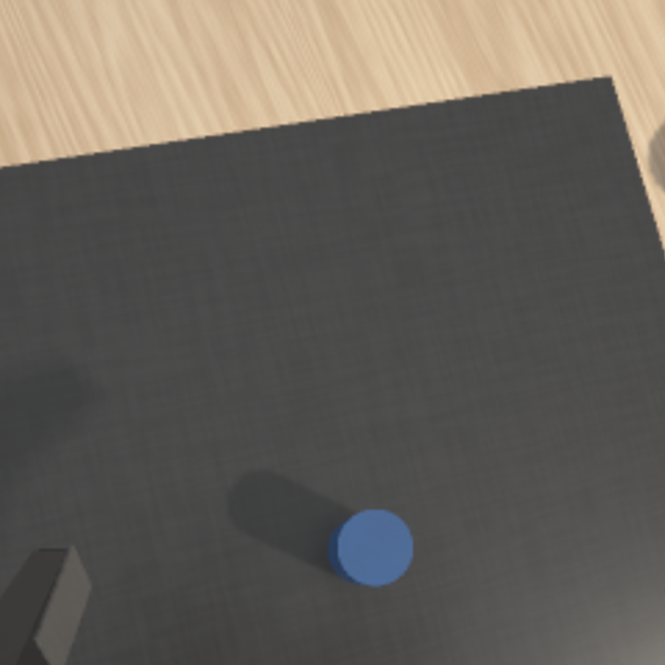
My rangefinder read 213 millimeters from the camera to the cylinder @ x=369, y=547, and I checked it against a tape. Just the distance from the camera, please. 213 millimeters.
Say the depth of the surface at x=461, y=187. 291 millimeters.
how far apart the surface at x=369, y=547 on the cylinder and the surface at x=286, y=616 46 millimeters.
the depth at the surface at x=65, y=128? 283 millimeters.
